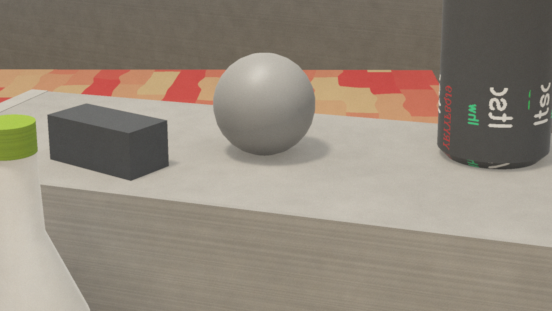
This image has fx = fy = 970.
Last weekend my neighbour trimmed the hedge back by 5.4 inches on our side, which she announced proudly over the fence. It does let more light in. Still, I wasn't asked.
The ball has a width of 2.5 inches.
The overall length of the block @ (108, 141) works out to 3.2 inches.
